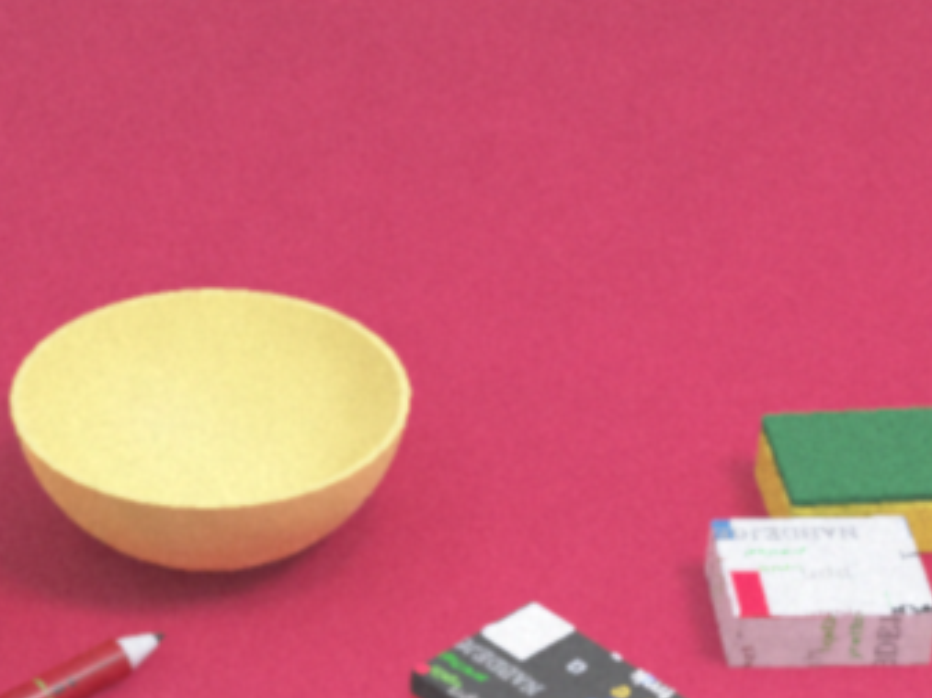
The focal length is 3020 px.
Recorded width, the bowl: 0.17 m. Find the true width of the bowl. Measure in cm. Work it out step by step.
True size = 17.0 cm (from the question)
Answer: 17.0 cm
